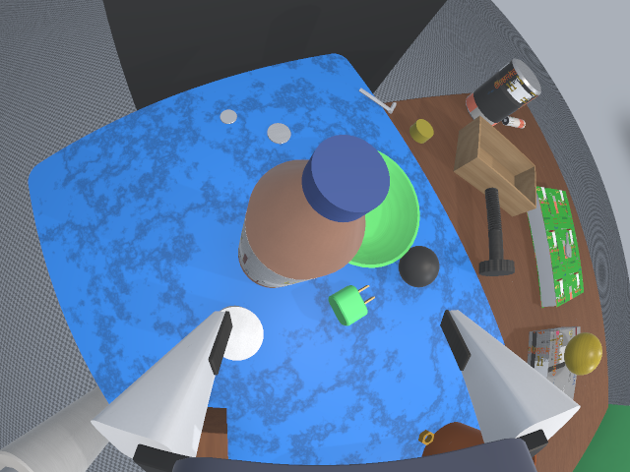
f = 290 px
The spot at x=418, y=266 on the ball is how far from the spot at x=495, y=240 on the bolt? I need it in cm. 14.1 cm
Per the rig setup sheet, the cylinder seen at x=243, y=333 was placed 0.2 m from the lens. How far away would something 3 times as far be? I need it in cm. 60 cm
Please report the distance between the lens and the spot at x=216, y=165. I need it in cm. 26.7 cm
